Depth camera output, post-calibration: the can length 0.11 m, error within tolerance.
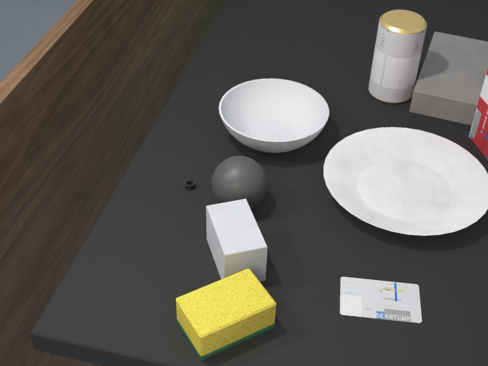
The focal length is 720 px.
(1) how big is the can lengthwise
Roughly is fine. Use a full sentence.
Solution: The true length of the can, not its pixel size, is 0.11 m.
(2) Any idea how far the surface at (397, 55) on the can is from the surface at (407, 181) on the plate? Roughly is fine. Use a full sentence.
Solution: From the surface at (397, 55) on the can to the surface at (407, 181) on the plate it is 0.16 m.
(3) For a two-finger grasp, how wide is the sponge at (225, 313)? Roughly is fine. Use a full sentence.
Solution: The physical width of the sponge at (225, 313) comes out to 0.05 m.
